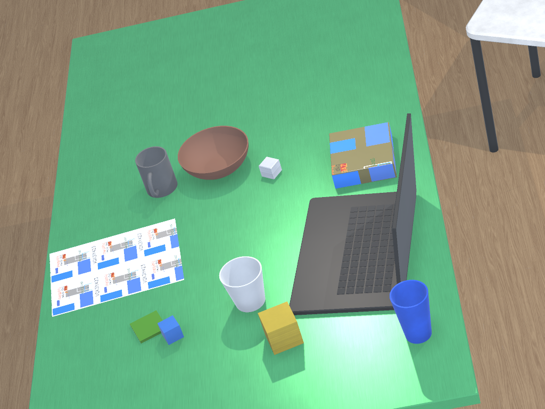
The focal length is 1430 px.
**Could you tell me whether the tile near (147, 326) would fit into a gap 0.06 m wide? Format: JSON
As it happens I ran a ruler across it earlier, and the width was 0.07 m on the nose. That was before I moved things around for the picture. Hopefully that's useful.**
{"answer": false}

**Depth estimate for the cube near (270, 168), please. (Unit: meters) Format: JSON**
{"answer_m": 3.66}

